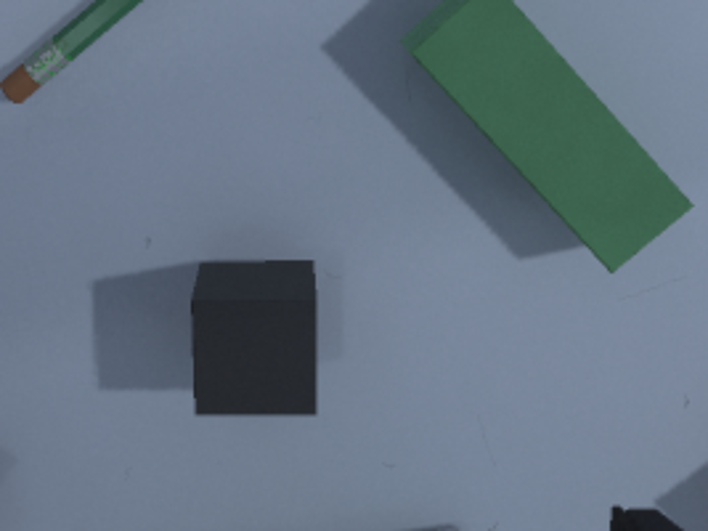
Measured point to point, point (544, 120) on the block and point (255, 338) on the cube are 0.104 m apart.
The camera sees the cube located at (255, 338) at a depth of 0.314 m.
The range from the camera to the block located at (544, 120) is 0.308 m.
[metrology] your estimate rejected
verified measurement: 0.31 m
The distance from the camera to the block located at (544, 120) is 0.31 m.
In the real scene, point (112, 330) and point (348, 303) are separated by 0.079 m, point to point.
